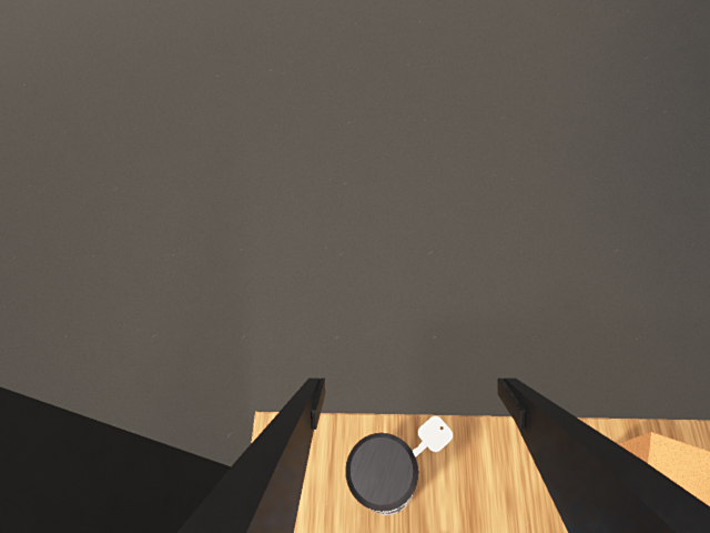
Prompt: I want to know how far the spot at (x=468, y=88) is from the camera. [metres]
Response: about 1.947m

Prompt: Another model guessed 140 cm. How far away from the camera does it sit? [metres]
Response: about 1.947m

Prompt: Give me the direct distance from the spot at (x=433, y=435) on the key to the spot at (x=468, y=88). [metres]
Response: about 1.749m

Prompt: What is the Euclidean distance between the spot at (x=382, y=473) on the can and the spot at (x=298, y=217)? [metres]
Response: about 1.428m

